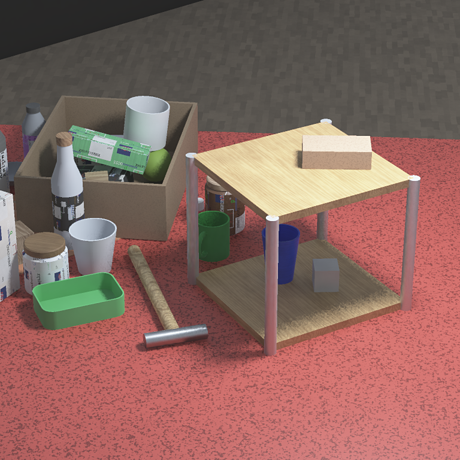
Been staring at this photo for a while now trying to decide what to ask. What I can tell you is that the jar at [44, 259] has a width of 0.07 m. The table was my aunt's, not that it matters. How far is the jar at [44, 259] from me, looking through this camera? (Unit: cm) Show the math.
Actual size = 7.0 cm (given)
Opposite edges: (23, 265), (67, 261)
Apparent size = √((67 - 23)² + (265 - 261)²) = 44 px
Focal length ≈ 1450 px
Distance from the camera = focal length × actual size / apparent size = 1450 × 7.0 / 44 = 230.7 cm
